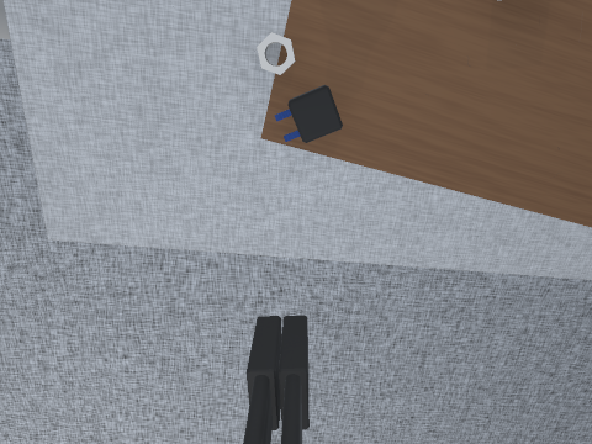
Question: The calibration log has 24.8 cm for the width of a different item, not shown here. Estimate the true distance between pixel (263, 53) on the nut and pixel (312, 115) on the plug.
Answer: About 7.1 cm, straight-line.

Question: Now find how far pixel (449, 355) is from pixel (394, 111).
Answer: Close to 115.1 cm.

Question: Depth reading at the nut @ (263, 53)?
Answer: 35.2 cm from the camera.

